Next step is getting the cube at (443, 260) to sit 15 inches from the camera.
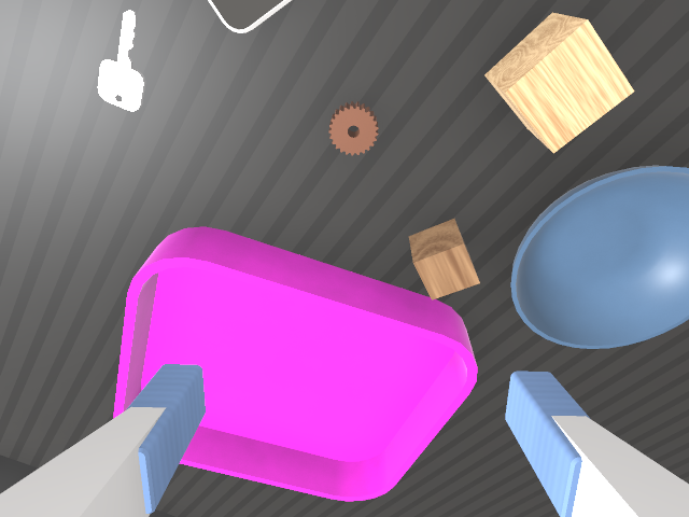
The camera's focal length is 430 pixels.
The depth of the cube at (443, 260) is 10.6 inches.
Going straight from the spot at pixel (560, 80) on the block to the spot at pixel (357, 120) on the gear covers 4.1 inches.
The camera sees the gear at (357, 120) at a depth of 9.7 inches.
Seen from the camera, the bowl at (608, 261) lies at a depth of 11.8 inches.
